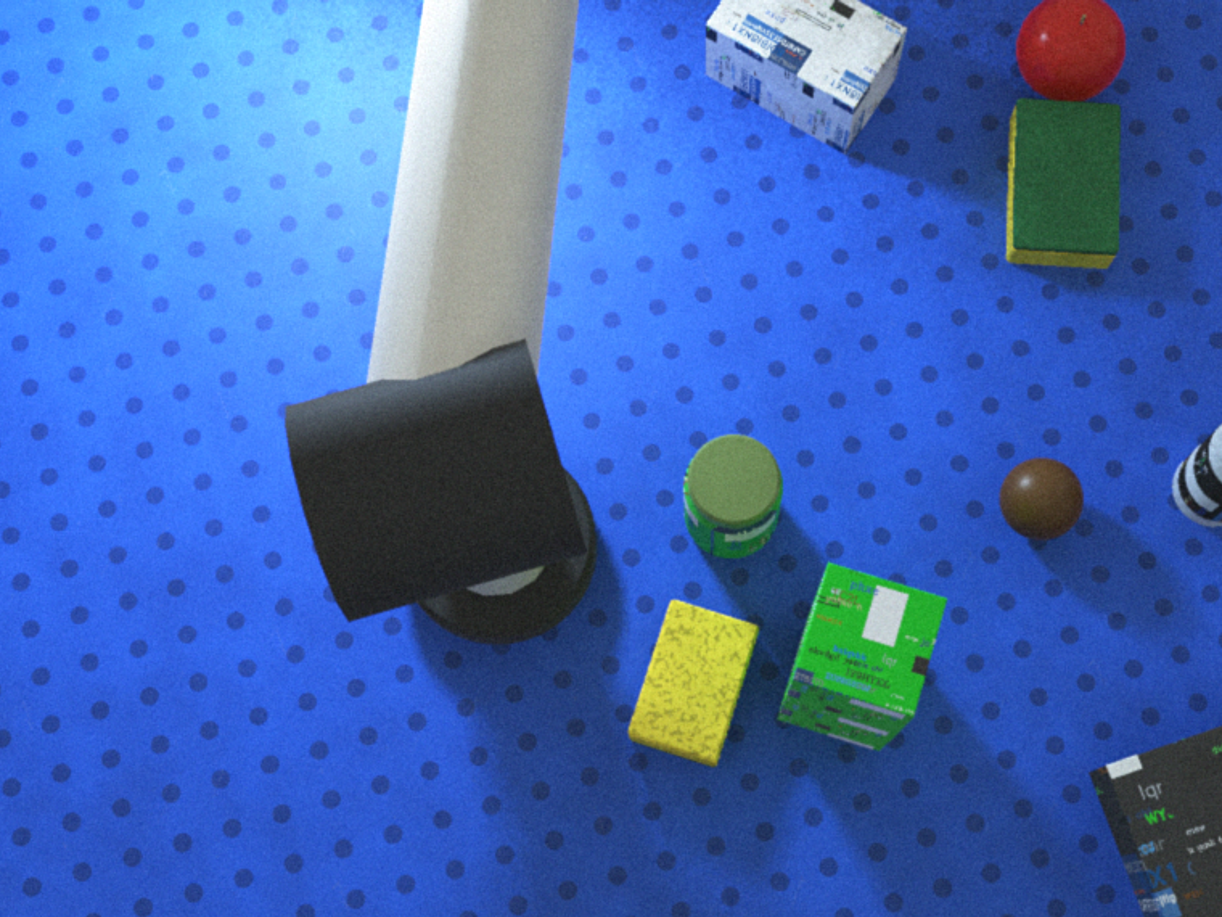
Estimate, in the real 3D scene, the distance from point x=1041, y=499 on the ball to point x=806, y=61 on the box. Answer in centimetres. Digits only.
34.4

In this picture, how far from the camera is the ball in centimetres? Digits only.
119.4

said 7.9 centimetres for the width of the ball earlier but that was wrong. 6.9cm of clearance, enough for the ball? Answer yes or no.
Yes.

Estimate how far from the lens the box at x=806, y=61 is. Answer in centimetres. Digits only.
124.4

